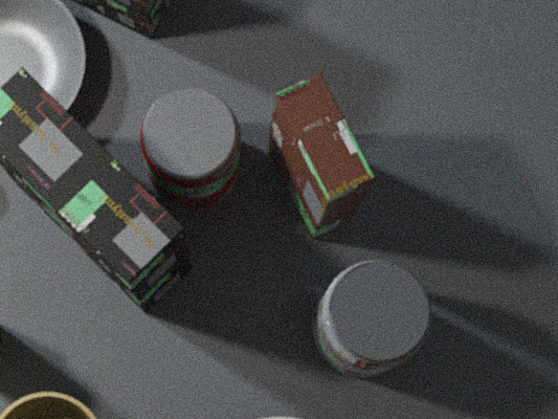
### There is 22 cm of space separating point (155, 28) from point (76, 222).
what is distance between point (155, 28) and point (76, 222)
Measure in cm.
22 cm

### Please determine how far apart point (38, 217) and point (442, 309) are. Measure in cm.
28 cm

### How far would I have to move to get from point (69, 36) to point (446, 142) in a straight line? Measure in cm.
26.8 cm

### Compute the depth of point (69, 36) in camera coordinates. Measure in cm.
81.3 cm

